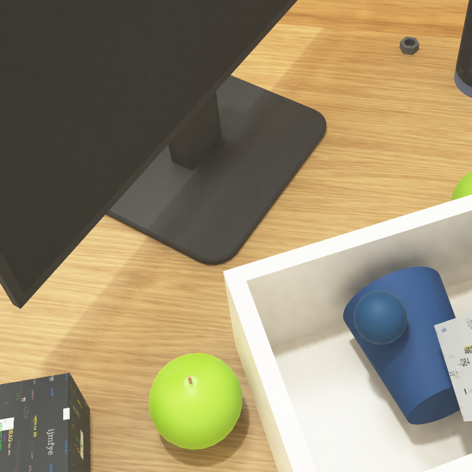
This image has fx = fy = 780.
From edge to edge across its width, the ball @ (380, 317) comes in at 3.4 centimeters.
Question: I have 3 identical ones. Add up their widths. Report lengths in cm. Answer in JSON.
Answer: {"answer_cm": 10.2}

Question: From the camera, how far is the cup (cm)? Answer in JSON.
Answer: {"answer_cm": 52}

